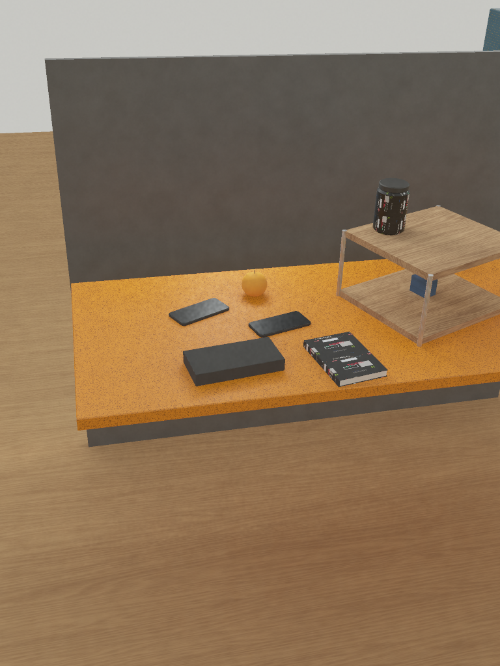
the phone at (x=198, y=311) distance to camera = 1.84 m.
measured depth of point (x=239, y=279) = 2.02 m.
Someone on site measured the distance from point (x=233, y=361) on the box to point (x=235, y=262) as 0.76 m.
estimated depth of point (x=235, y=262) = 2.31 m.
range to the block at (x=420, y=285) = 1.91 m.
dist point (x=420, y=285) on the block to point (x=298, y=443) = 0.9 m.
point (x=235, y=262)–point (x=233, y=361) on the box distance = 0.76 m.
